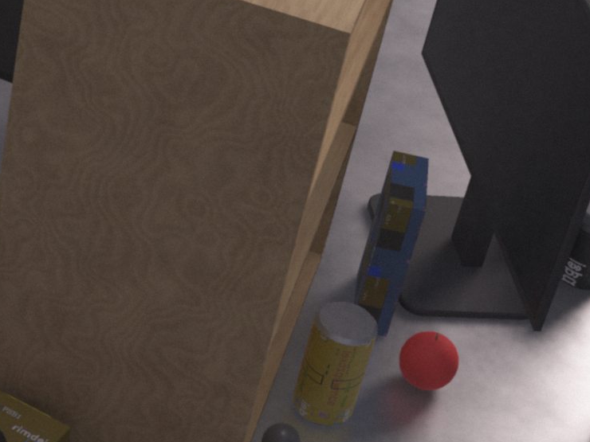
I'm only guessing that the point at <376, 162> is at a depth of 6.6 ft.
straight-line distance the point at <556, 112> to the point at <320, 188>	0.8 ft.
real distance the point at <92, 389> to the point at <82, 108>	1 ft.
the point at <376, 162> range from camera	7.8 ft.
